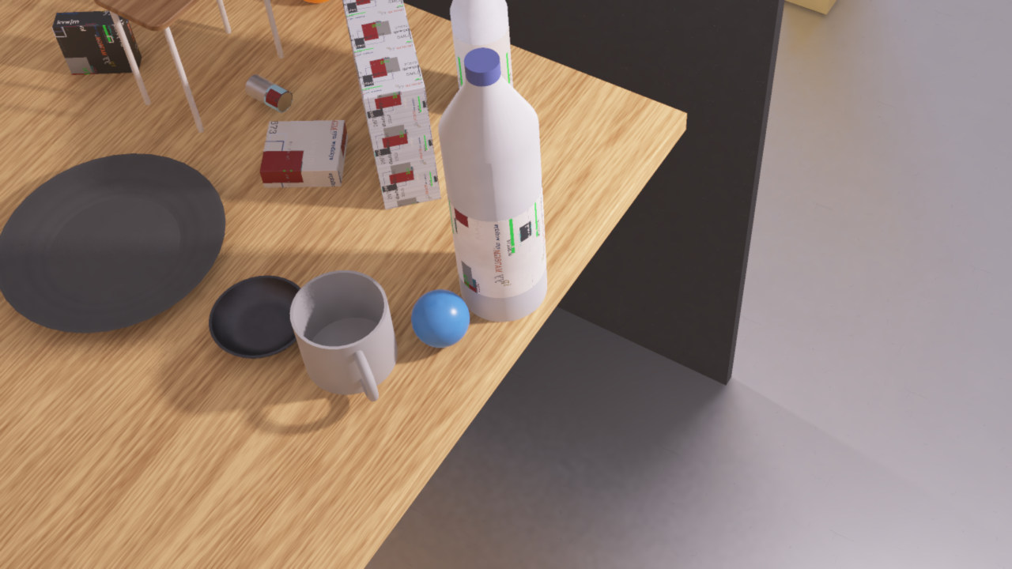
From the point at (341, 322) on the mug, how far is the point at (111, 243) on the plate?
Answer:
I get 0.28 m.
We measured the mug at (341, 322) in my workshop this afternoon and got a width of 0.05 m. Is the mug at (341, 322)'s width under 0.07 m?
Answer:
Yes.
